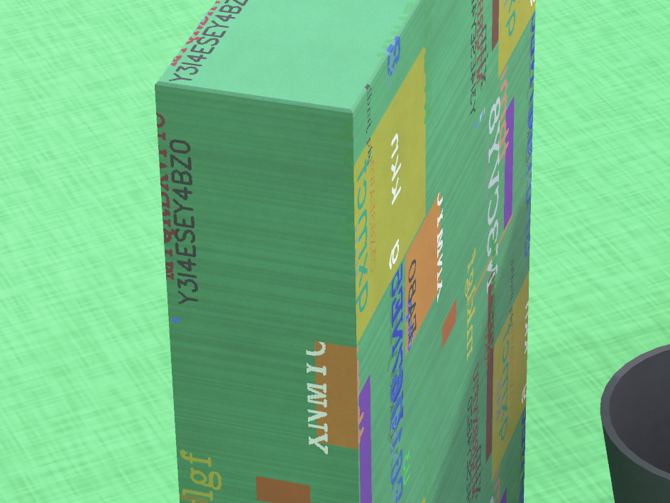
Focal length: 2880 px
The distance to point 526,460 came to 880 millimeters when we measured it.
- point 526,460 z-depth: 880 millimeters
